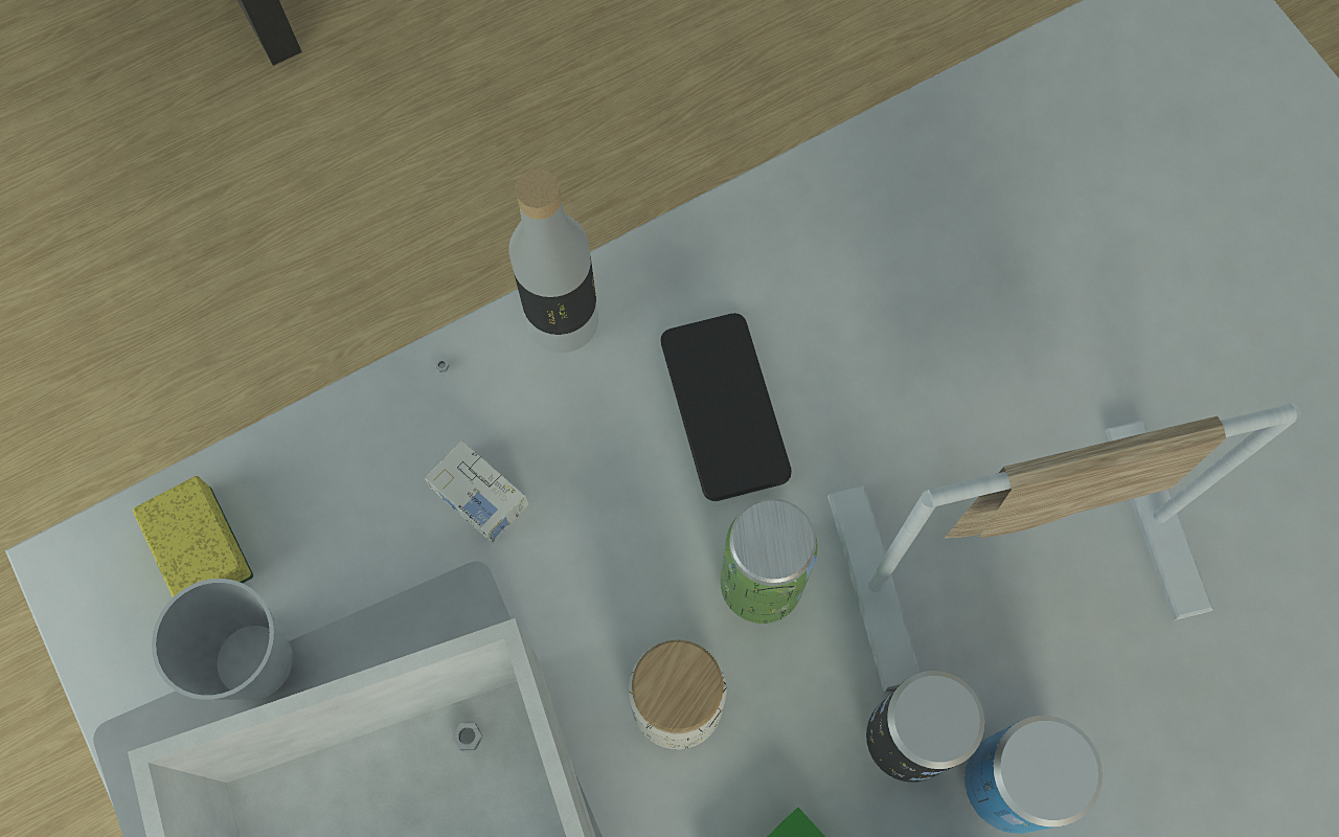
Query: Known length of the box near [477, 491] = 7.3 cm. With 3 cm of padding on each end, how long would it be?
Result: 13.3 cm.
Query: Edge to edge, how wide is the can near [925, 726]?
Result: Roughly 6.4 cm.
